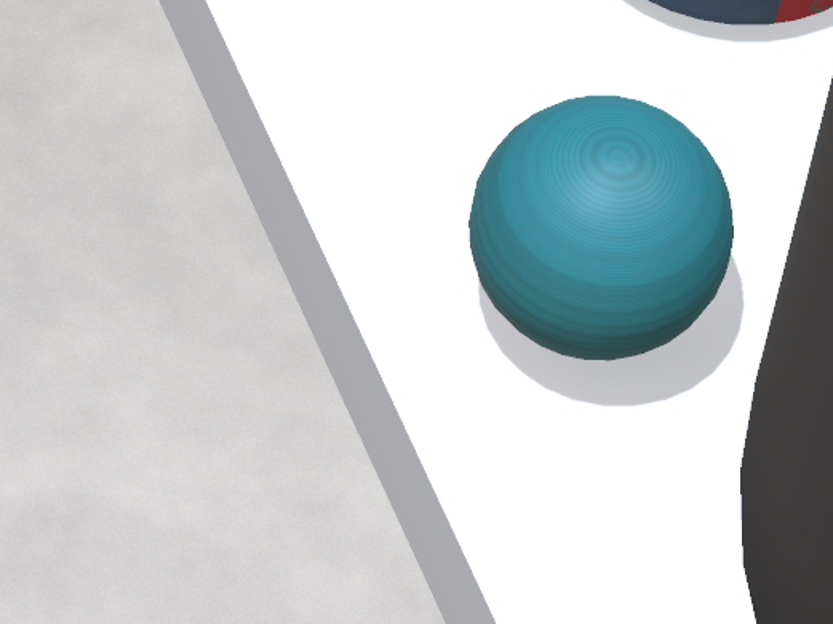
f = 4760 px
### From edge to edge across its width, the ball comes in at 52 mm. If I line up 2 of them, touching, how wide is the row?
It works out to 104 mm.

